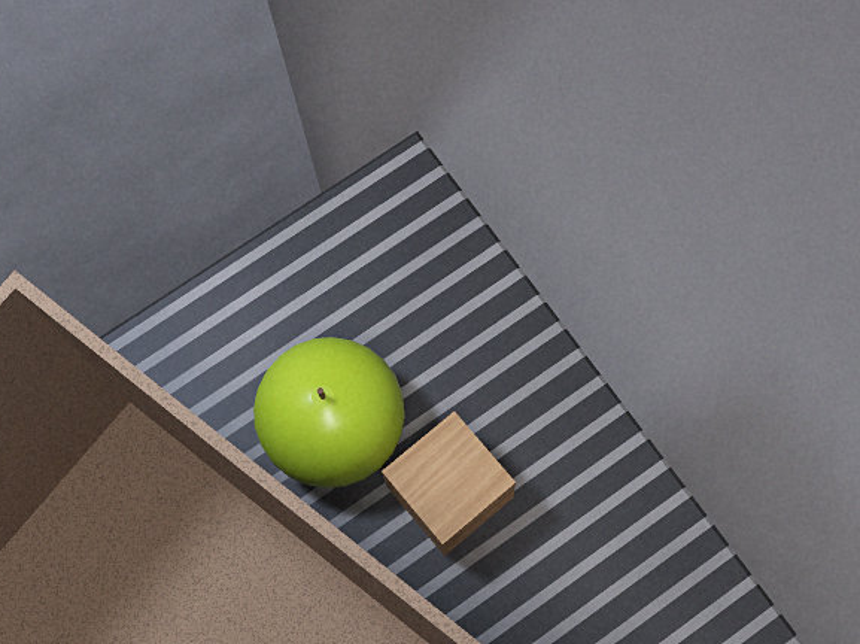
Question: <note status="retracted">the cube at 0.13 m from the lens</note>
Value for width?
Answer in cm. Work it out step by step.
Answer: Depth: about 59.7 cm
Opposite edges: (410, 515), (488, 450)
Span in pixels = sqrt((488 - 410)^2 + (515 - 450)^2) = 102 px
Focal length: about 1480 px
True span = depth * span in pixels / focal length = 59.7 * 102 / 1480 = 4.1 cm
